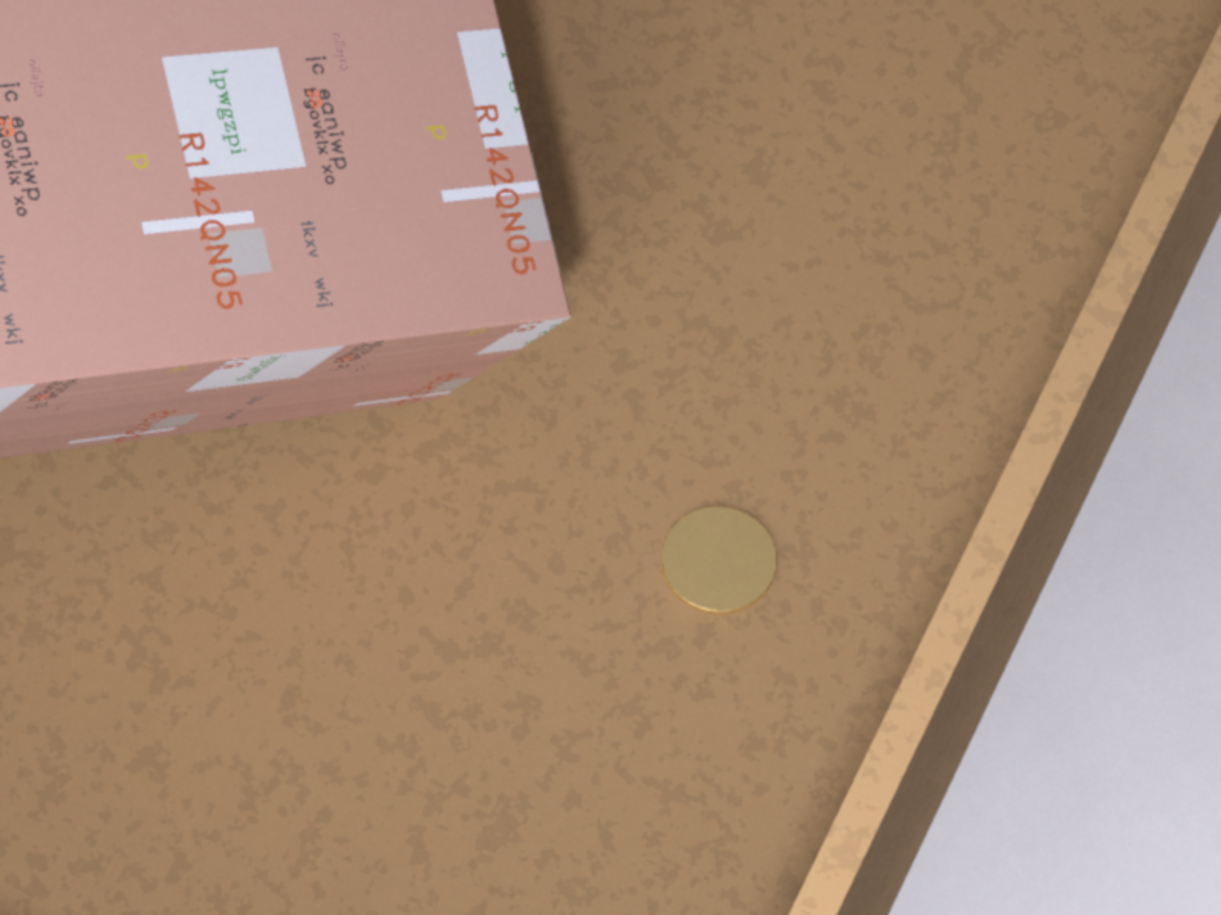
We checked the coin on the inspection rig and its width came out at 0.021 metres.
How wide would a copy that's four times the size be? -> 0.084 metres
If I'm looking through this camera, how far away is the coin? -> Approximately 0.752 metres
